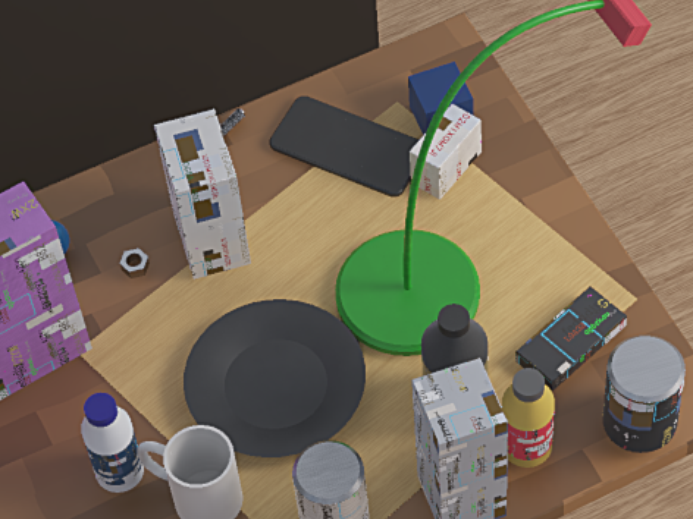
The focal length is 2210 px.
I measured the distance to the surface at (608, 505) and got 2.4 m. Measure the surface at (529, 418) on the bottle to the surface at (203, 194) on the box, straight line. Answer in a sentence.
Measured point to point, the surface at (529, 418) on the bottle and the surface at (203, 194) on the box are 0.3 m apart.
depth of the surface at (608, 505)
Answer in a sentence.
The camera sees the surface at (608, 505) at a depth of 2.4 m.
